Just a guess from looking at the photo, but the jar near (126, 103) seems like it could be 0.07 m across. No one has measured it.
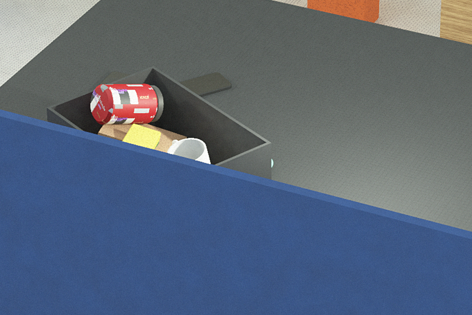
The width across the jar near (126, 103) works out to 0.08 m.
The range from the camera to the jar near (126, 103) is 4.25 m.
